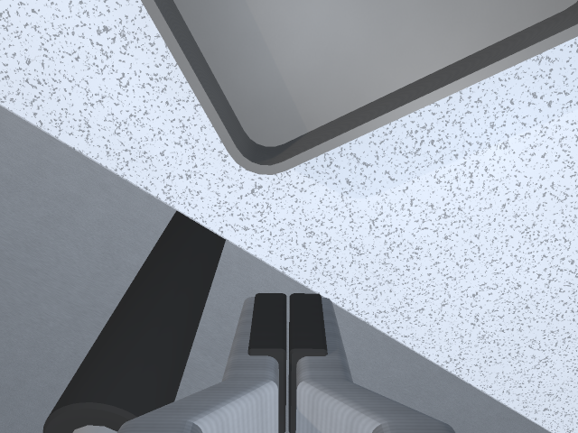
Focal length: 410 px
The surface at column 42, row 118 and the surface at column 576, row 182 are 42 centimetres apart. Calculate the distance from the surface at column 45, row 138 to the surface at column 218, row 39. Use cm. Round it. 148
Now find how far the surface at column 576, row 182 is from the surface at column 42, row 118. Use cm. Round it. 42
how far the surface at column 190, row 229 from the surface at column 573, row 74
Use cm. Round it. 61
